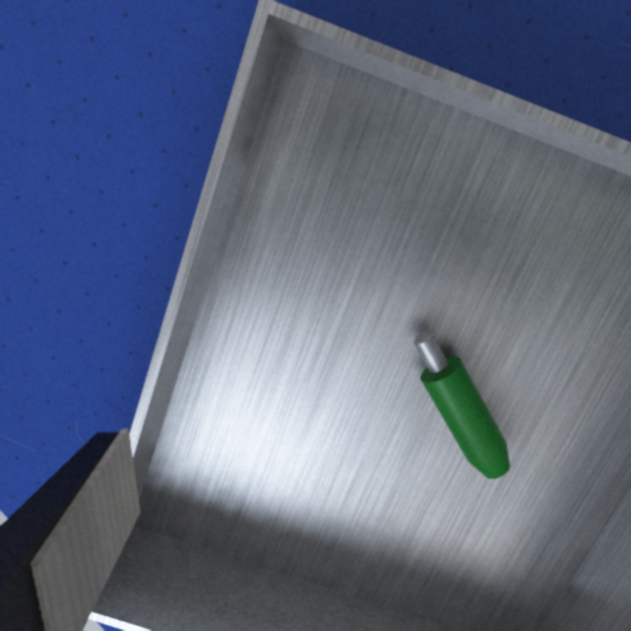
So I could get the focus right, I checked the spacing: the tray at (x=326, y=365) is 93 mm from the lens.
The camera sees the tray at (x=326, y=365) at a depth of 93 mm.
